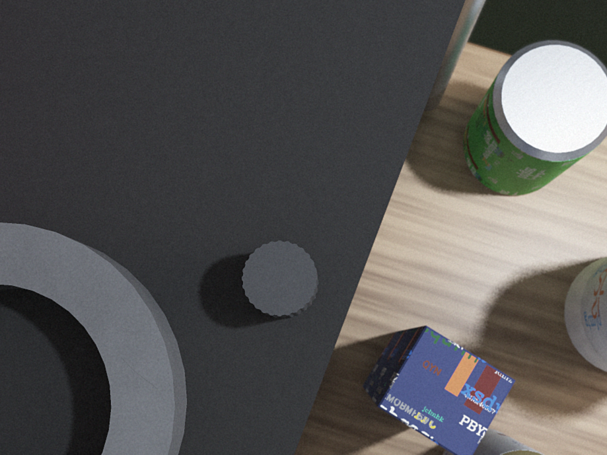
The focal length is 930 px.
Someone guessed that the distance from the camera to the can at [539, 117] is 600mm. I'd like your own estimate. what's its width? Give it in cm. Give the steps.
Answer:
Distance ~ 49.5 cm
Edges: (500, 69), (572, 165)
Size in pixels = sqrt((572 - 500)**2 + (165 - 69)**2) = 120 px
Real size = distance * size in pixels / focal length = 49.5 * 120 / 930 = 6.4 cm
